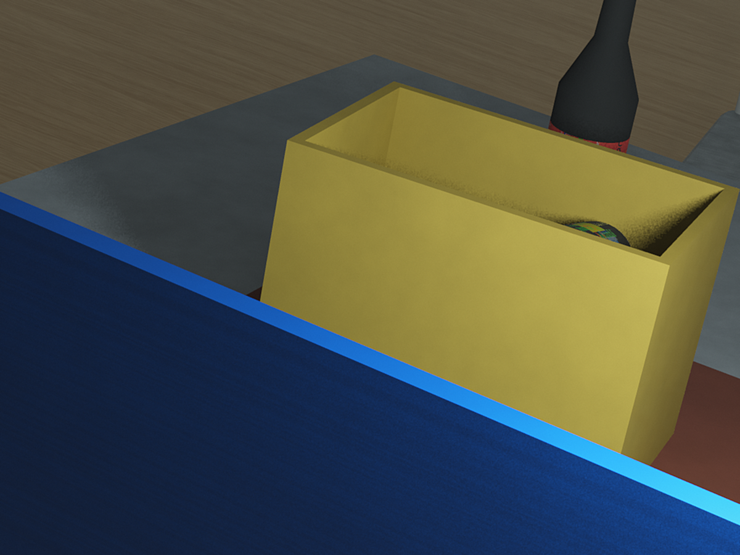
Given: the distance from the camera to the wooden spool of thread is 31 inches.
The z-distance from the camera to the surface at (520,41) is 195.2 inches.
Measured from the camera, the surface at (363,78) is 91.8 inches away.
